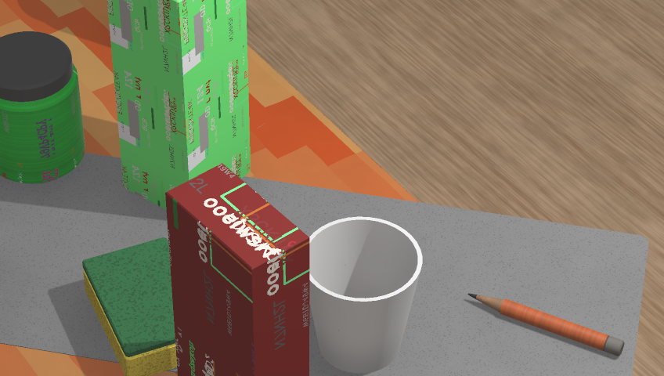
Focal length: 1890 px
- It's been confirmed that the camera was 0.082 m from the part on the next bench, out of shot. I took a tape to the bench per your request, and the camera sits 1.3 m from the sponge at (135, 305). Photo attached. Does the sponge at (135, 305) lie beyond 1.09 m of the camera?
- Yes
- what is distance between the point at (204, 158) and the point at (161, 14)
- 0.14 m
